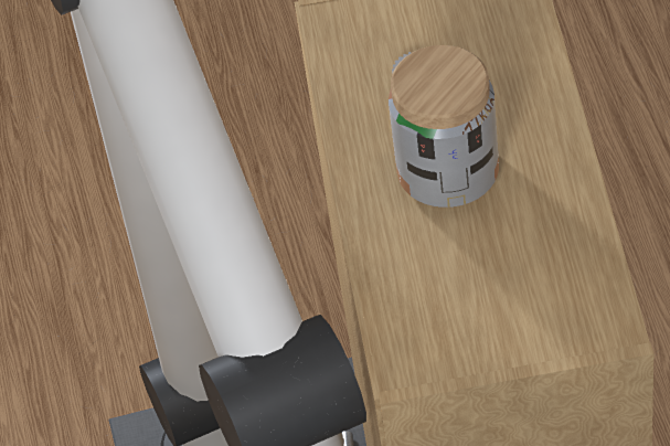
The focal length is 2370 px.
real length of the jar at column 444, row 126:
12 cm.
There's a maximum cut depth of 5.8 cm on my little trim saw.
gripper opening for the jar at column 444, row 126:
8 cm.
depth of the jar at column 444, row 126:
169 cm.
